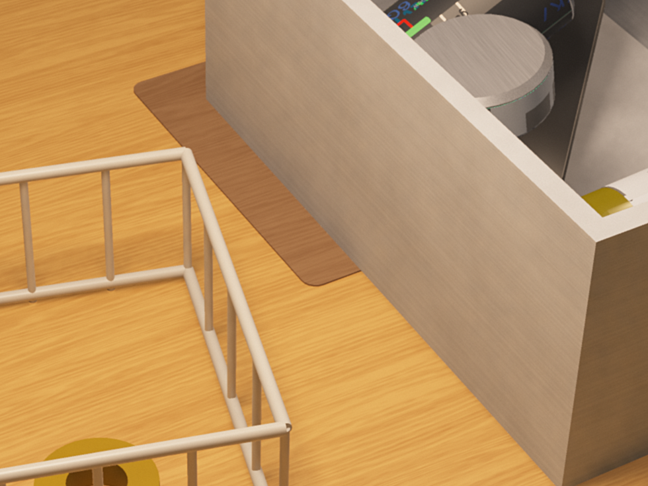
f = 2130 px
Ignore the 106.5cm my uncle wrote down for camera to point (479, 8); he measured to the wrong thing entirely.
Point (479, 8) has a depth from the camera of 124.4cm.
